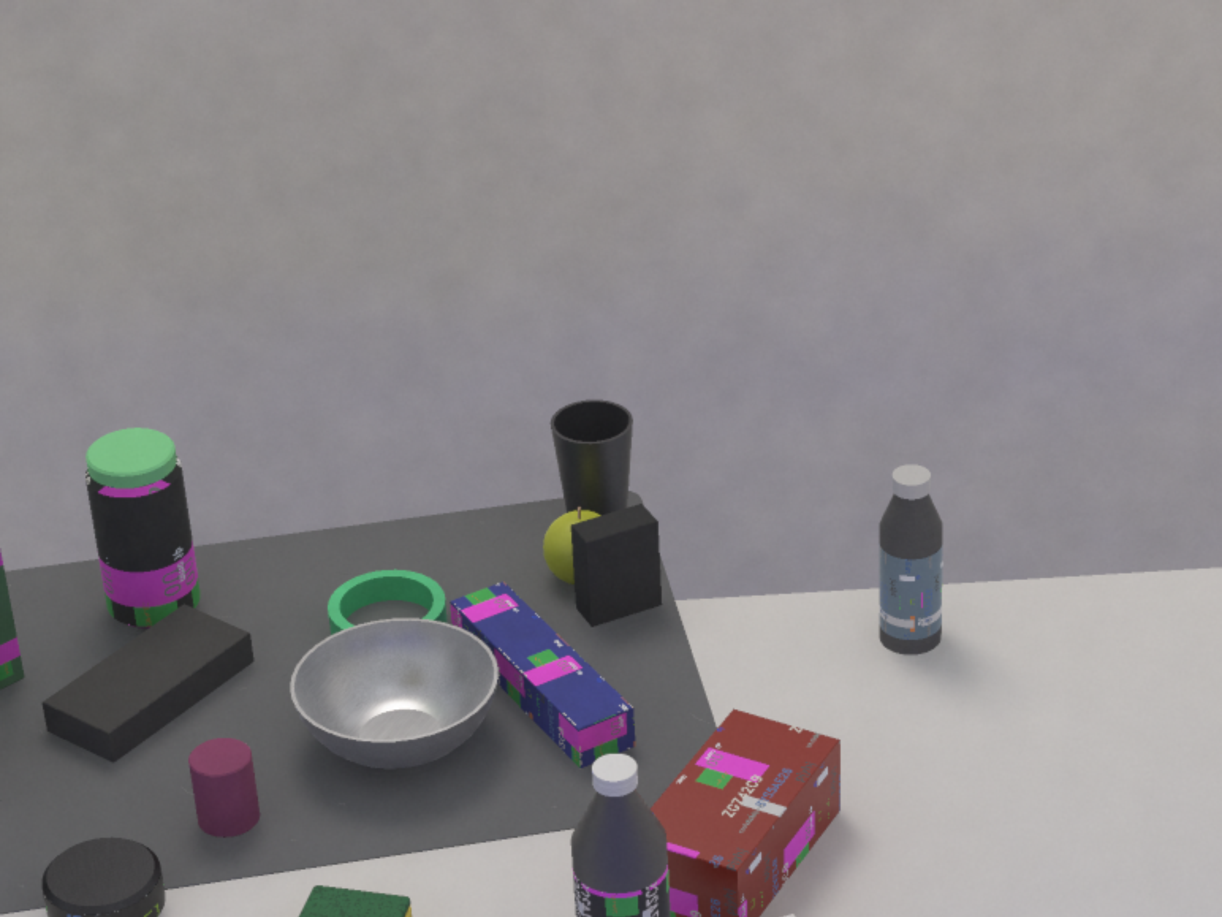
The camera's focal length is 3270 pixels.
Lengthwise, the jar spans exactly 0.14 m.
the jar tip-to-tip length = 0.14 m.
